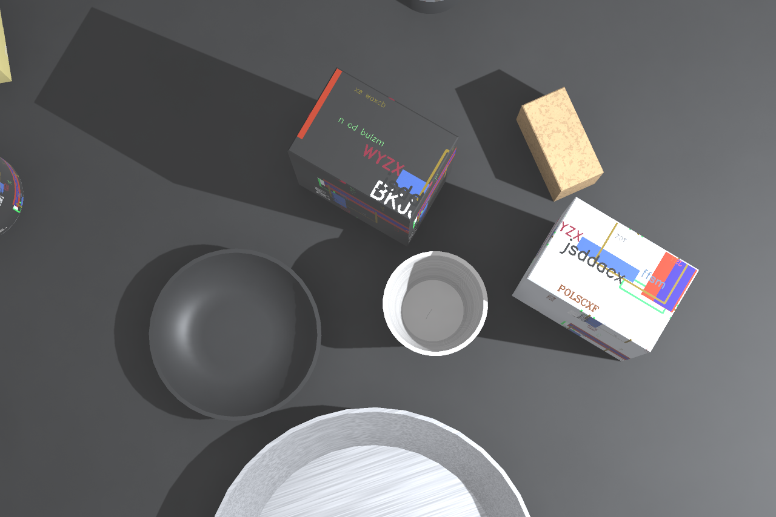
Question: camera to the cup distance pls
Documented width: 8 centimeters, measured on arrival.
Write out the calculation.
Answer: Real size = 8.0 cm (your figure)
Endpoints: (383, 303), (487, 303)
Apparent size = 487 - 383 = 104 px
Focal length ≈ 1900 px
Depth = focal length * real size / apparent size = 1900 * 8.0 / 104 = 146.2 cm
